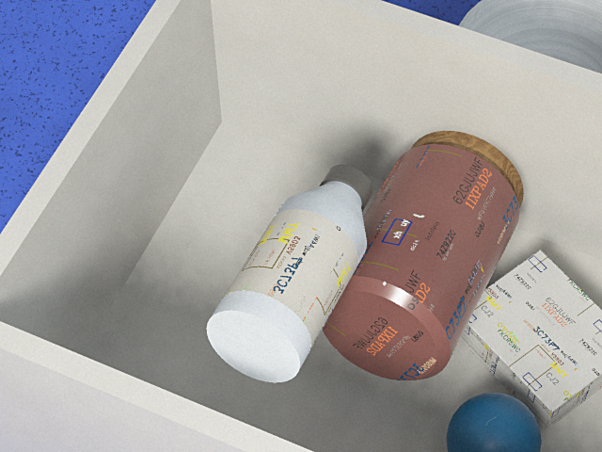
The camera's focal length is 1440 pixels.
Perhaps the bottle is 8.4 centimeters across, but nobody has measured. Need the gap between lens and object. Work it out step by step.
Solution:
Real size ≈ 5.5 cm
Edge pixels: (256, 244), (340, 295)
Apparent size = √((340 − 256)² + (295 − 244)²) = 98 px
Depth = focal length × real size ÷ apparent size = 1440 × 5.5 ÷ 98 = 80.8 cm
